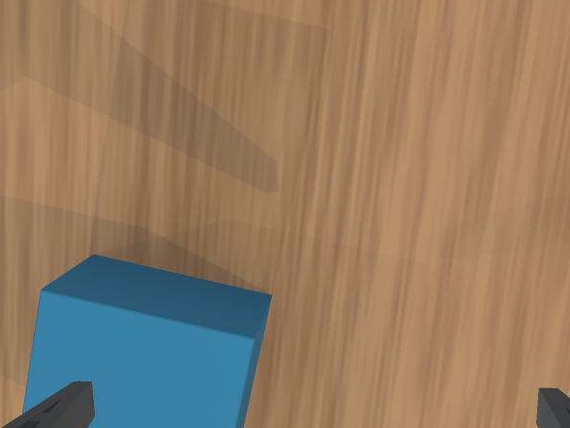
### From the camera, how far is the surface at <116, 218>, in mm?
225

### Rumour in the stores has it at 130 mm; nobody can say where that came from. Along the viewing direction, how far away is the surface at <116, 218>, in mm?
225

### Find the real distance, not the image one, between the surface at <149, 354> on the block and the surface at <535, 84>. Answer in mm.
132

